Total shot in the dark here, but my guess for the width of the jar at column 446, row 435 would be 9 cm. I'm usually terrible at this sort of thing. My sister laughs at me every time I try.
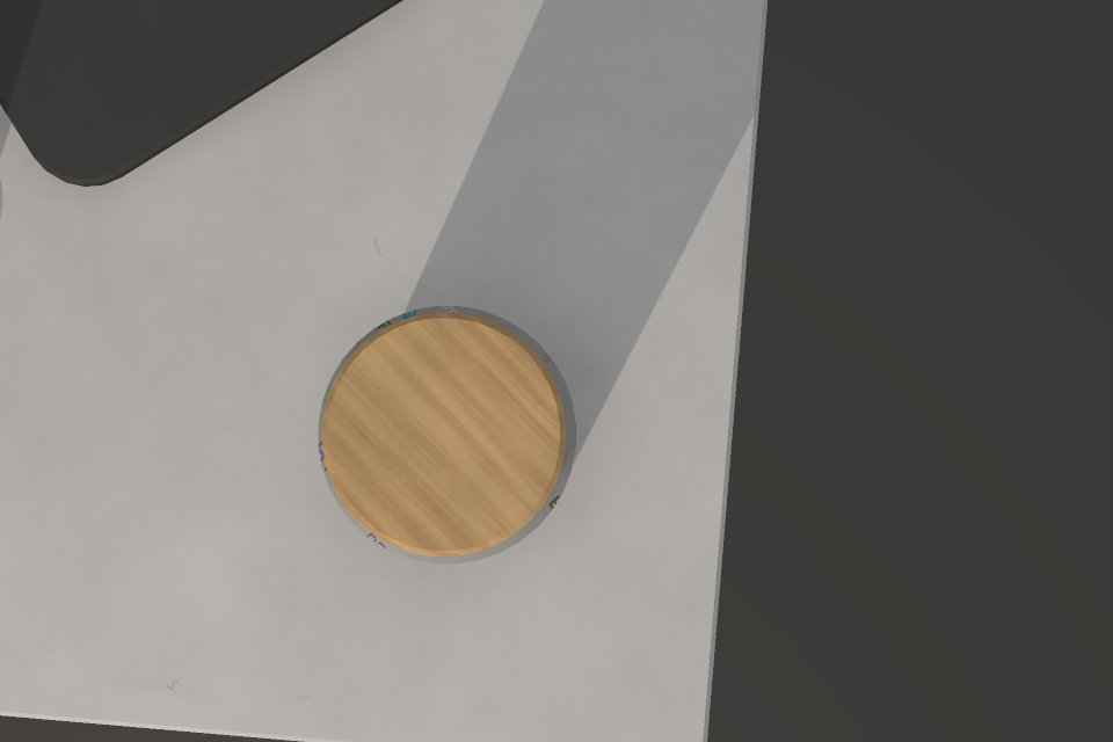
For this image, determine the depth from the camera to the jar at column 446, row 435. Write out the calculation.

Actual size ~ 8.7 cm
Edges: (319, 434), (575, 434)
Size in the image = 575 - 319 = 256 px
Focal length ~ 1930 px
Depth = focal length * actual size / size in the image = 1930 * 8.7 / 256 = 65.6 cm
